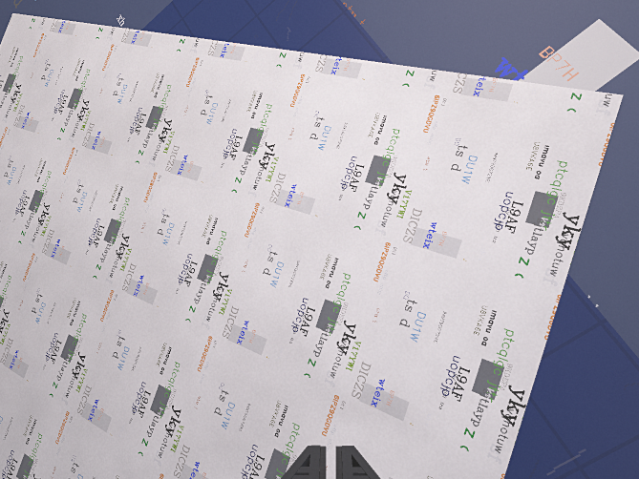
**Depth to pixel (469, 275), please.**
13.6 centimeters

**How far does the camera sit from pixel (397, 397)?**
13.8 centimeters

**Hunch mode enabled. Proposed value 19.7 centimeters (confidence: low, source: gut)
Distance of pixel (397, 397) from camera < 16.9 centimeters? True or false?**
true

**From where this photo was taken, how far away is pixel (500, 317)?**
13.1 centimeters

